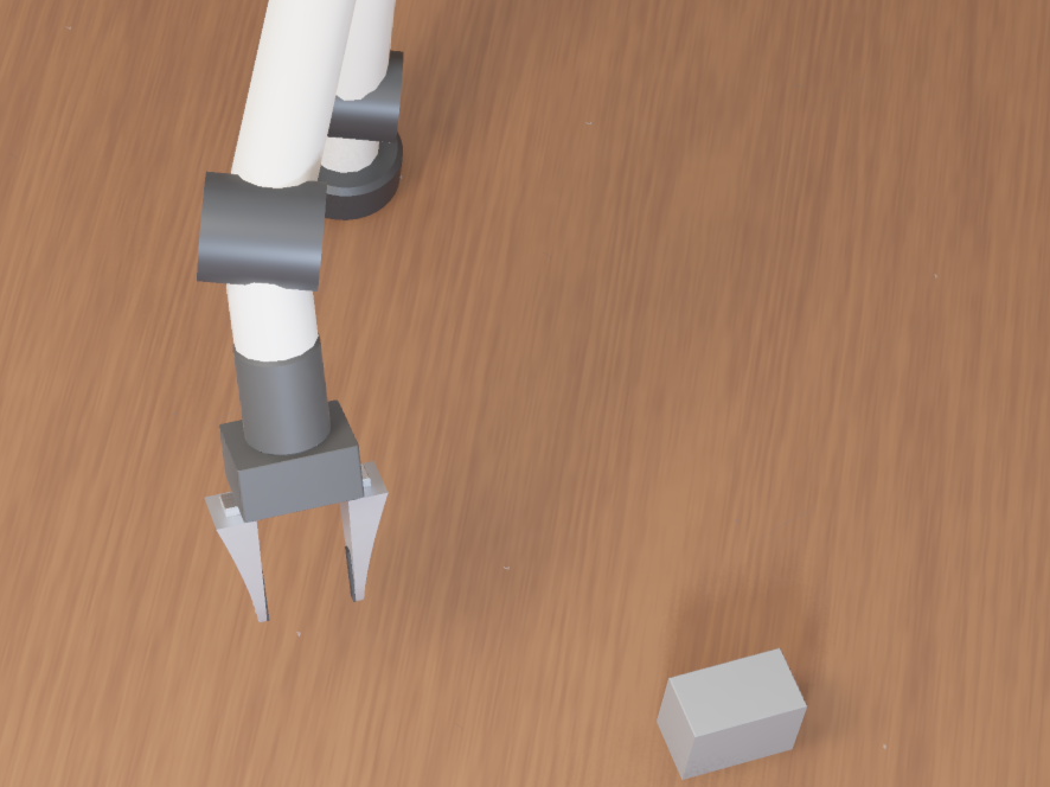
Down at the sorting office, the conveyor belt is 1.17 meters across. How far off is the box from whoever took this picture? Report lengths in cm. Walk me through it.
Real size ≈ 9.0 cm
Edge pixels: (661, 732), (800, 694)
Apparent size = sqrt((800 - 661)^2 + (732 - 694)^2) = 144 px
Focal length ≈ 3520 px
Depth = focal length * real size / apparent size = 3520 * 9.0 / 144 = 220.0 cm
